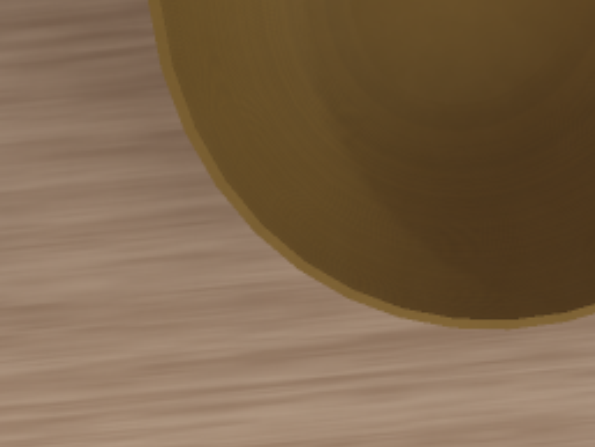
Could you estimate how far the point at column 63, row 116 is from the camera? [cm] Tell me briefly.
Estimated at 25.8 centimetres.

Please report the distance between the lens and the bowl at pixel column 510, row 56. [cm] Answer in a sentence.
It's 25.3 centimetres away.

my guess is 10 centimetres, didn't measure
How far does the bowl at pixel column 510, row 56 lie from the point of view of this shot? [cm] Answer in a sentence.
The depth is 25.3 centimetres.

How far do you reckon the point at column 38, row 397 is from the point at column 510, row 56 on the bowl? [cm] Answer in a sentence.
My estimate is 21.8 centimetres.

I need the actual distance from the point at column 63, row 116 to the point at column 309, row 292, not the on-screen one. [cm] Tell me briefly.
roughly 10.9 centimetres

